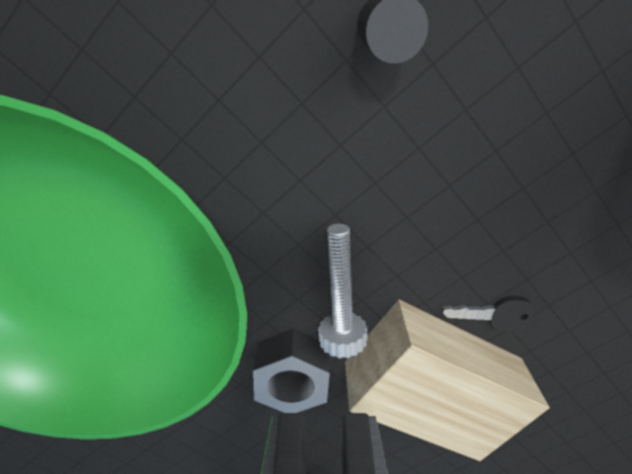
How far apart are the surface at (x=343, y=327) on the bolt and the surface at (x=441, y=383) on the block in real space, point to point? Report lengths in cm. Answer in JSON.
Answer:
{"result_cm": 5.3}
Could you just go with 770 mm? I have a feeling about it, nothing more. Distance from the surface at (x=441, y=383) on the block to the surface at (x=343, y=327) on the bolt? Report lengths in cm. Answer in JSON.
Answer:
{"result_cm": 5.3}
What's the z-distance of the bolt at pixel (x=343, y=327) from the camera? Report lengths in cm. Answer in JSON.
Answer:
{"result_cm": 20.2}
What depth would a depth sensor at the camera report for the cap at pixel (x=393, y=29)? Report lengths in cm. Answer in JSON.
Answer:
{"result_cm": 12.4}
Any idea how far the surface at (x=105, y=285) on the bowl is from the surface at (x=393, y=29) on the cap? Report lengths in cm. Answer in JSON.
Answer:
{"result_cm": 17.1}
